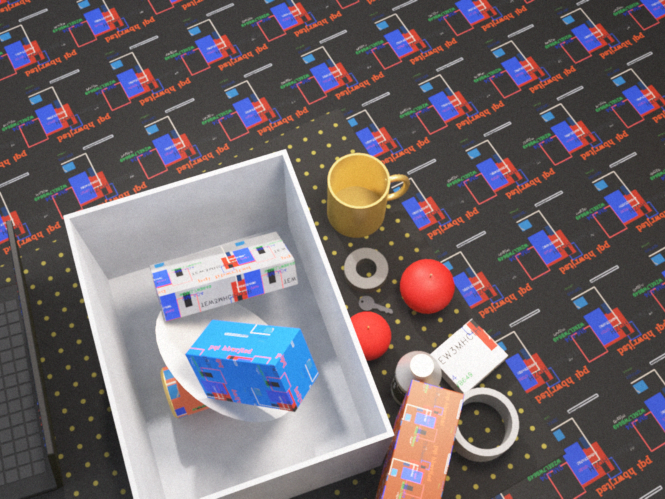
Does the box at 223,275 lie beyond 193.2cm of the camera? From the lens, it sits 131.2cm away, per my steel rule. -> No.
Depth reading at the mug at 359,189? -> ~162.2cm.
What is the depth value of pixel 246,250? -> ~137.3cm.
